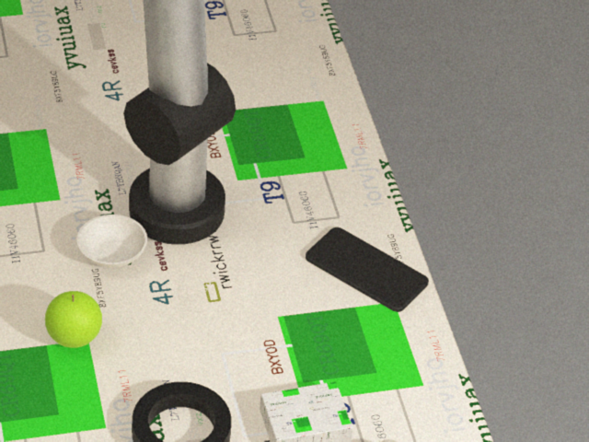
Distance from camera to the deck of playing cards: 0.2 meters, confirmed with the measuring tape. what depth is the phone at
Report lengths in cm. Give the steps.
Real span ~ 14.8 cm
Edges: (318, 241), (416, 297)
Span in the image = sqrt((416 - 318)**2 + (297 - 241)**2) = 113 px
Focal length ~ 1950 px
Distance = focal length * real span / span in the image = 1950 * 14.8 / 113 = 255.4 cm
